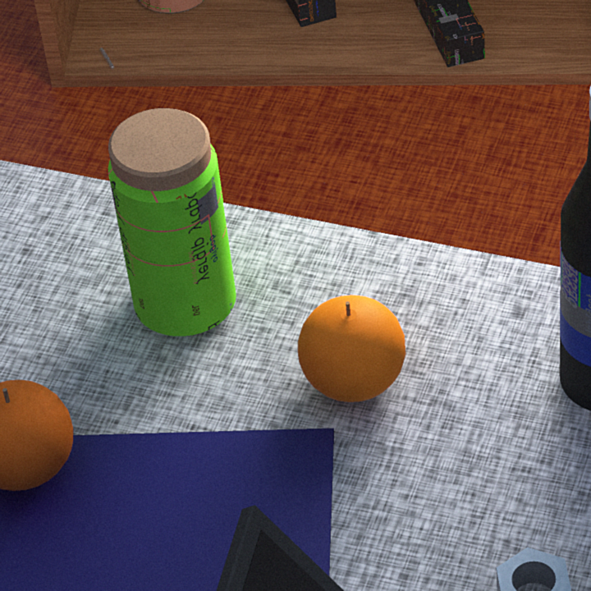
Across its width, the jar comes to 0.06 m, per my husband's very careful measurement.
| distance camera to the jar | 1.29 m. |
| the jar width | 0.06 m. |
